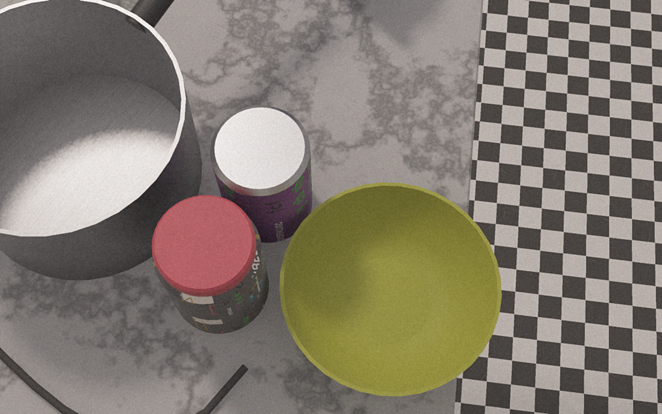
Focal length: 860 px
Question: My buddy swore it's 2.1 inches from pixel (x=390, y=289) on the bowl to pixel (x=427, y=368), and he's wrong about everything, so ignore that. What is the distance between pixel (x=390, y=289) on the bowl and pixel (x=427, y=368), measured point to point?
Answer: Approx. 3 inches

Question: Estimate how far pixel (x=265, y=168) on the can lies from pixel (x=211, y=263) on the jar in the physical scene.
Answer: Approx. 3.2 inches

